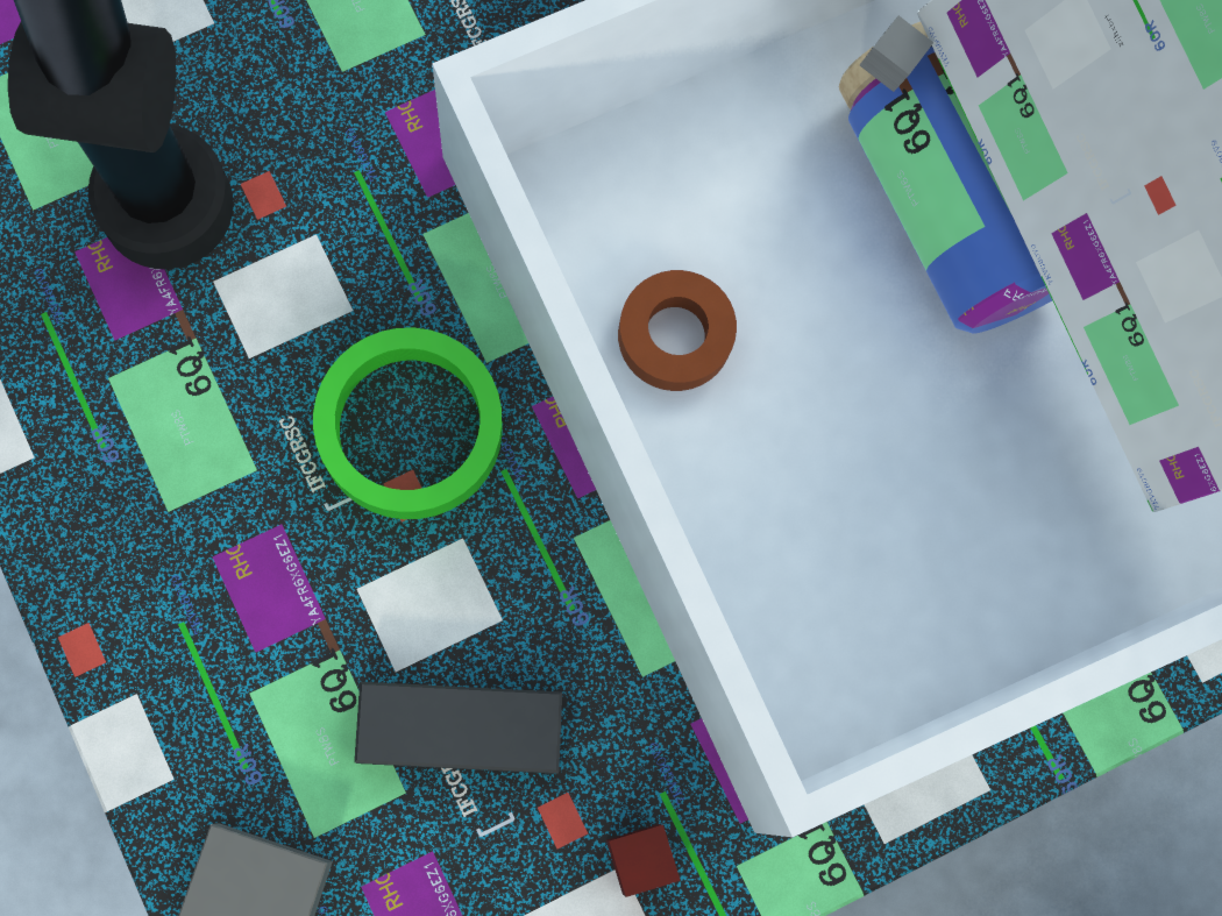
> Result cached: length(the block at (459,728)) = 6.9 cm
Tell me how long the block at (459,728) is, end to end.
6.9 cm
